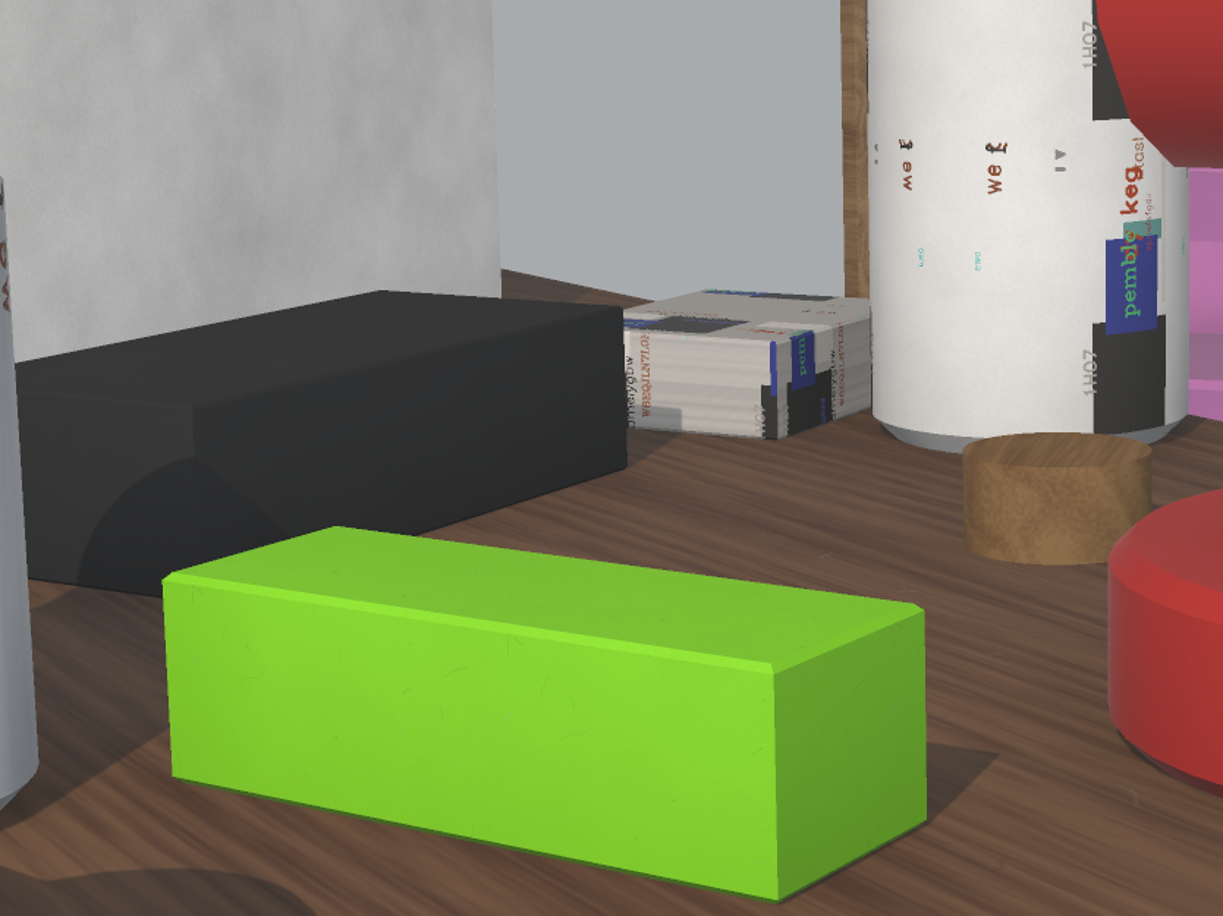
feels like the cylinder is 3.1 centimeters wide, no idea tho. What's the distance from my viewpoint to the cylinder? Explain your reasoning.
Real size ≈ 4.2 cm
Edges: (964, 498), (1151, 498)
Size in pixels = 1151 - 964 = 187 px
Focal length ≈ 2920 px
Distance from the camera = focal length × real size / size in pixels = 2920 × 4.2 / 187 = 65.6 cm
